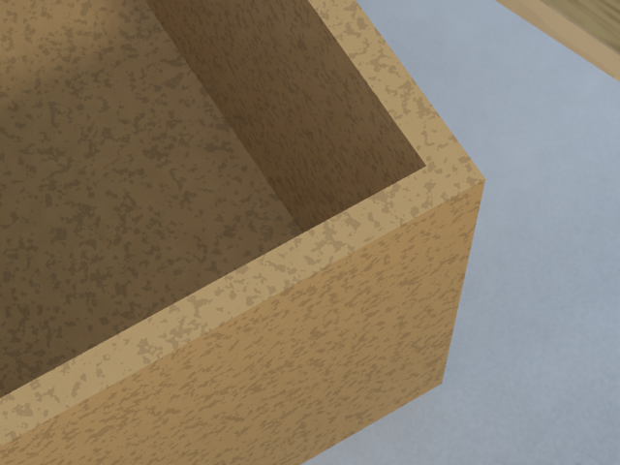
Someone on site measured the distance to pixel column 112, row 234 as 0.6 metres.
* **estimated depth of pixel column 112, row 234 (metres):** 0.6
